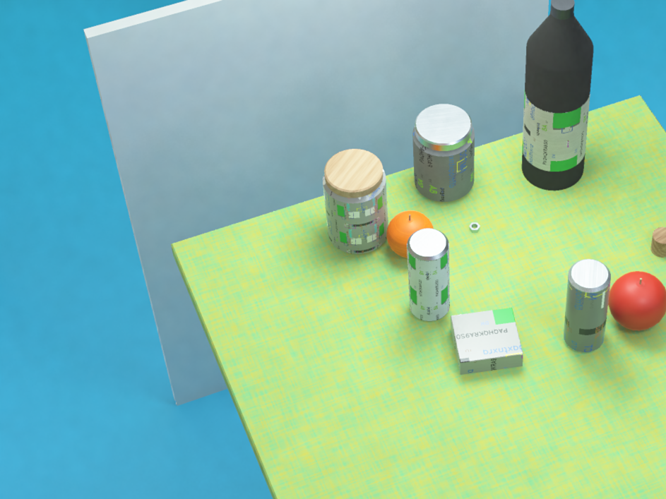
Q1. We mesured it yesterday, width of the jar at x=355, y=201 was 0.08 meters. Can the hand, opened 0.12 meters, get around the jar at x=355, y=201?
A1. yep

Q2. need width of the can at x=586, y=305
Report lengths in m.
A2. about 0.05 meters

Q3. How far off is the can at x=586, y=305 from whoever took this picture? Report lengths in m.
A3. about 2.02 meters

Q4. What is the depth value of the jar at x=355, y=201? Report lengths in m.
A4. about 2.11 meters

